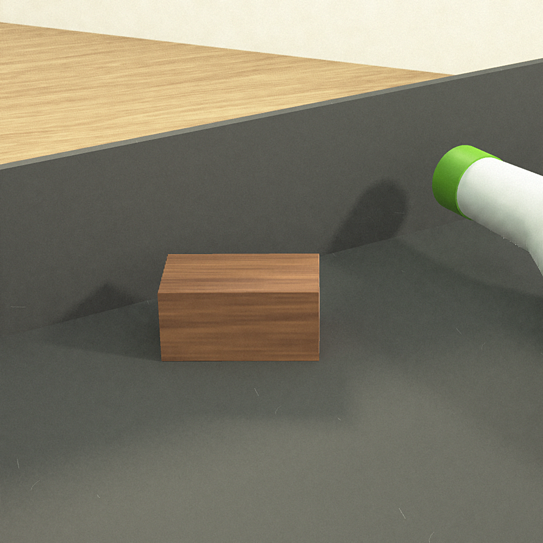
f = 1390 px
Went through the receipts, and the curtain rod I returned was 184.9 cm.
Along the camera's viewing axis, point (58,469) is 47.8 cm out.
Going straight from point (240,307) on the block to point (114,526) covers 12.1 cm.
